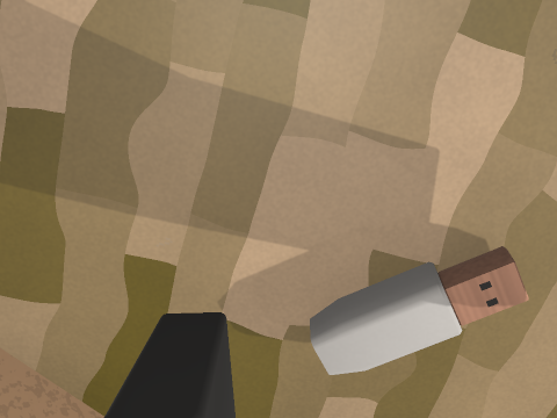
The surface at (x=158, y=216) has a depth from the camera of 10.7 centimeters.
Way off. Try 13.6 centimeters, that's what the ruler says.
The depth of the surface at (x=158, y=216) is 13.6 centimeters.
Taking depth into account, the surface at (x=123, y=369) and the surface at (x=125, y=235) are 3.6 centimeters apart.
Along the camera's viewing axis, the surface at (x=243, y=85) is 12.4 centimeters out.
